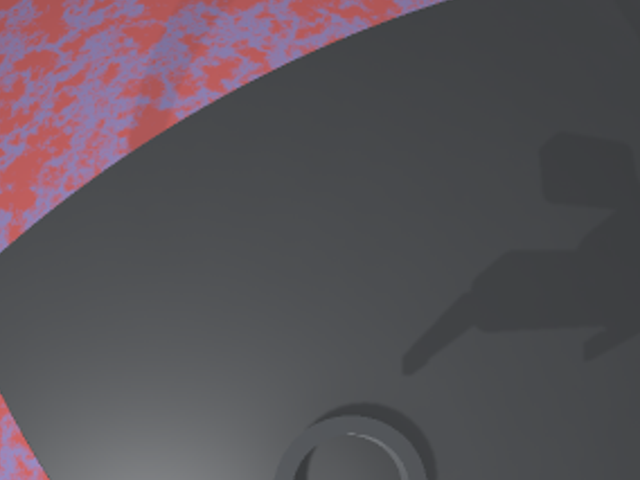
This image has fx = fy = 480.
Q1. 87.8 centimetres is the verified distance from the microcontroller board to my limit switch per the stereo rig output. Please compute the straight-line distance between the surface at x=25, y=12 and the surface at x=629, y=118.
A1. Roughly 214.5 centimetres.

